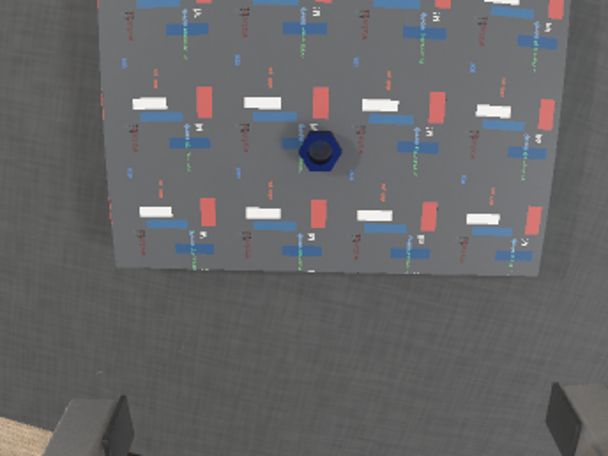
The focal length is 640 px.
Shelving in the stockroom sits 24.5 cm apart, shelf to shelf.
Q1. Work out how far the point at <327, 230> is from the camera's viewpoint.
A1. About 34.8 cm.

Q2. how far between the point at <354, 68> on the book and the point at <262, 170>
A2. About 7.3 cm.

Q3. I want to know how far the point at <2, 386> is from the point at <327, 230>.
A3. About 27.3 cm.

